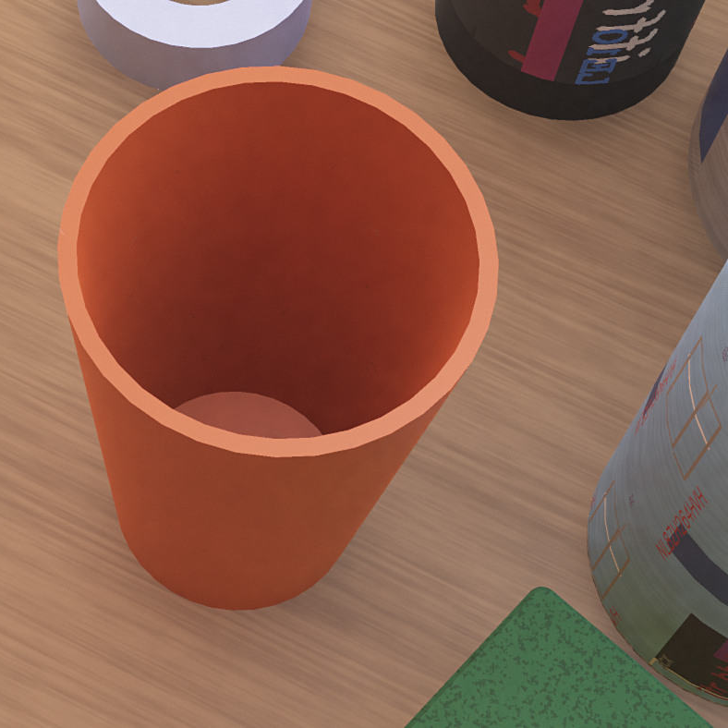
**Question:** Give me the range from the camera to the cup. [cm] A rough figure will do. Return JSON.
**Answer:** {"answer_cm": 42}

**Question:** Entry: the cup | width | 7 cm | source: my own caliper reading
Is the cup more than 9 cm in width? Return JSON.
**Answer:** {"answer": false}

